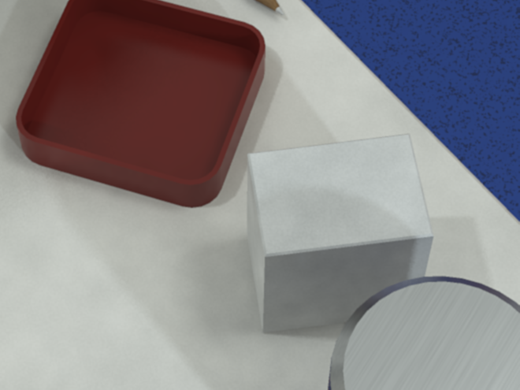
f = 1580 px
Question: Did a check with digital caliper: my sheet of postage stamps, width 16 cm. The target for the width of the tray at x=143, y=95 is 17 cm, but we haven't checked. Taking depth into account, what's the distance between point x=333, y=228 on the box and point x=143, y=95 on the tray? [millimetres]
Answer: around 142 mm

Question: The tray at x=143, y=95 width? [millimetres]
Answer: around 93 mm

